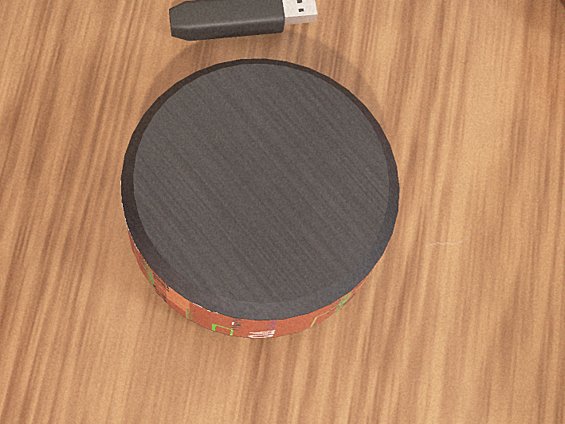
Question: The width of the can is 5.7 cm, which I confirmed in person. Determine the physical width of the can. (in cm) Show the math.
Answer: Real size = 5.7 cm (from the question)
There's nothing to calculate: the width is 5.7 cm.
